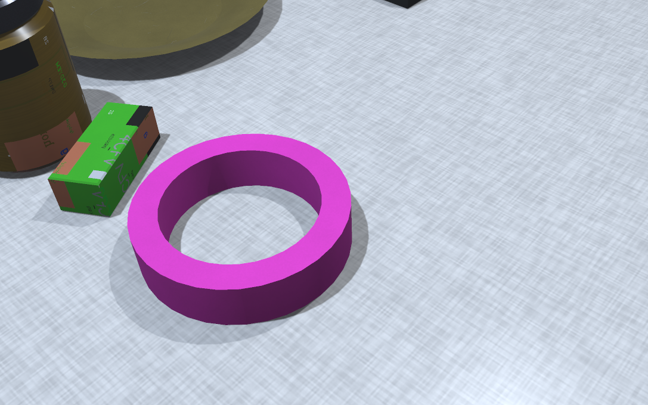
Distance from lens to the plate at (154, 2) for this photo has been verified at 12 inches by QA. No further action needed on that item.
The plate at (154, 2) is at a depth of 12 inches.
